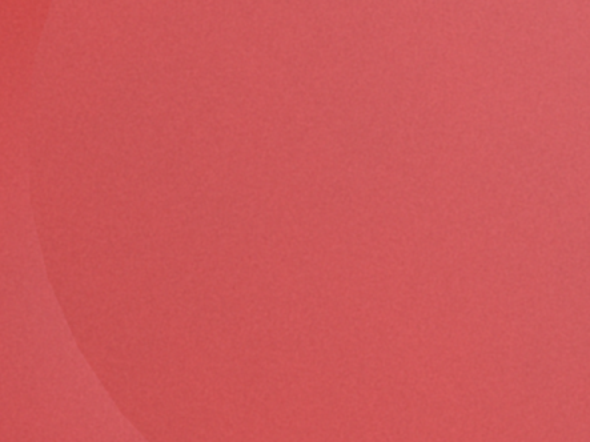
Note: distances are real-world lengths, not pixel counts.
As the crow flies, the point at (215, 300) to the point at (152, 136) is 28 mm.
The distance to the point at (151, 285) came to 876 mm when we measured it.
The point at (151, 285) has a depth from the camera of 876 mm.
